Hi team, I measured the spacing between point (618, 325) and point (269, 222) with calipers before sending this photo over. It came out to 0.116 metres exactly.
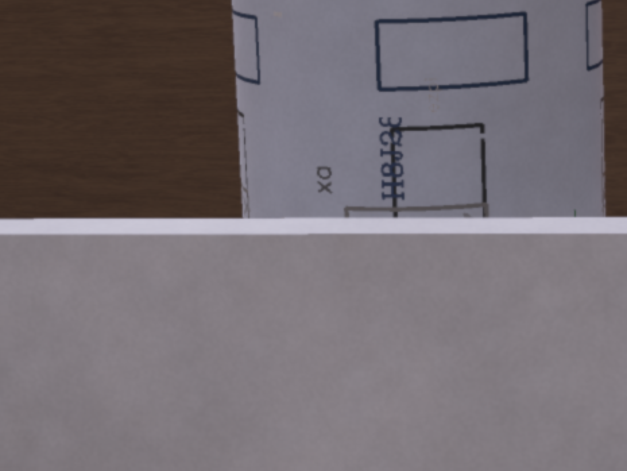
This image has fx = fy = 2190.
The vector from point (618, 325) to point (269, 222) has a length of 0.116 metres.
